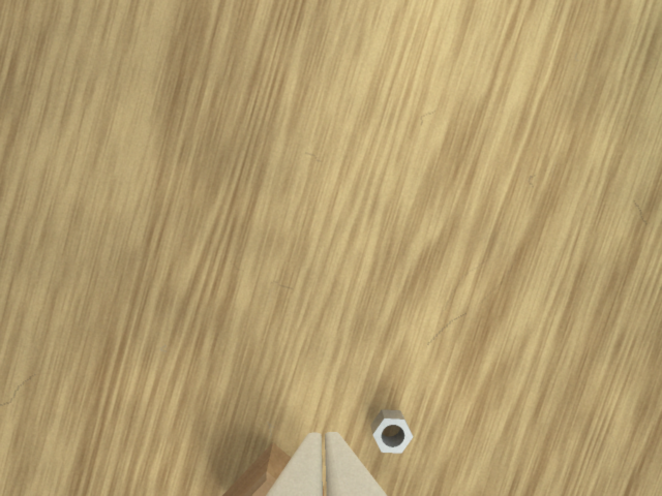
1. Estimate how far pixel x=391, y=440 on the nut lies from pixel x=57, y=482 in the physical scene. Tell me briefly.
Straight line: 12.7 cm.
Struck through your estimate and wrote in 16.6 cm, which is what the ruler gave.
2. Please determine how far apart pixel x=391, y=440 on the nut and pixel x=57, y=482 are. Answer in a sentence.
It's 16.6 cm, as stated.
